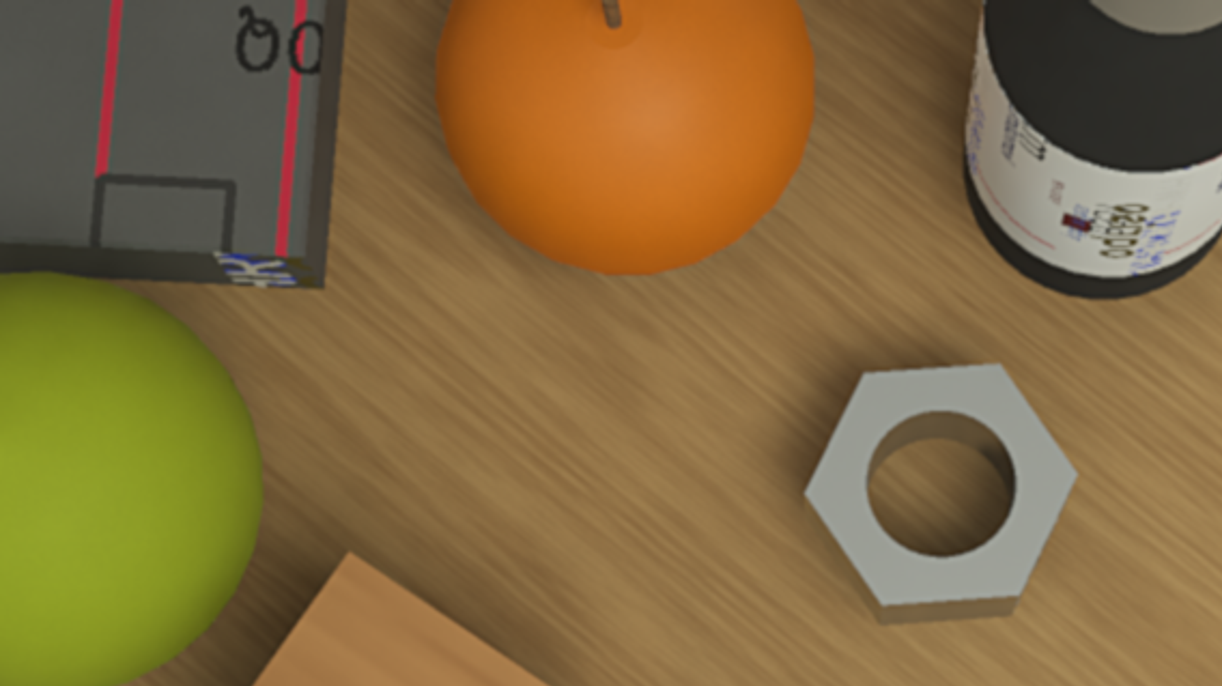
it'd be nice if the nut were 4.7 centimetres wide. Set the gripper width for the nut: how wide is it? 3.9 centimetres or so.
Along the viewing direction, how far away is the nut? That's 48.9 centimetres.
